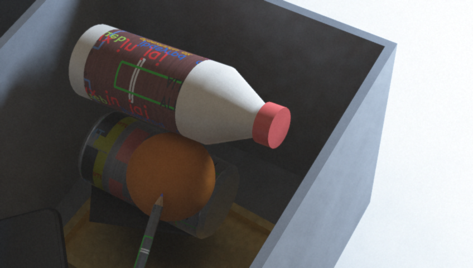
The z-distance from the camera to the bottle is 61 cm.
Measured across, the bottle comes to 5.7 cm.
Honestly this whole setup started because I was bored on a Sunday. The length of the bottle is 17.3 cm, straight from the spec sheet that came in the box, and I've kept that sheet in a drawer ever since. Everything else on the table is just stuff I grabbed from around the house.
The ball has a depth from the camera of 60.6 cm.
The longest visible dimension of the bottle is 17.3 cm.
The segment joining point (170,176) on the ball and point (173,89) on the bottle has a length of 6.1 cm.
